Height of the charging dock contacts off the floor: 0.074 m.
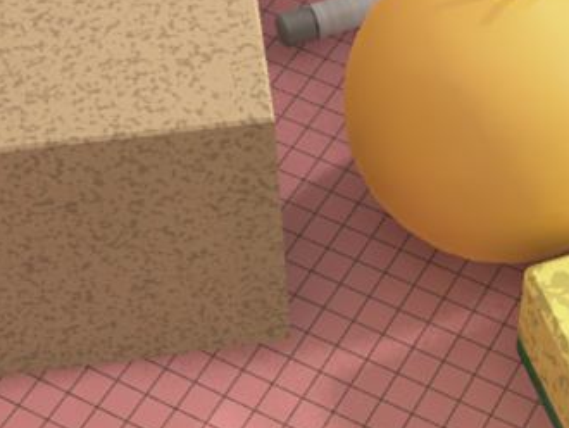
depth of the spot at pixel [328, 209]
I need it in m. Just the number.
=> 0.432
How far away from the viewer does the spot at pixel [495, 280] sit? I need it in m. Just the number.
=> 0.414
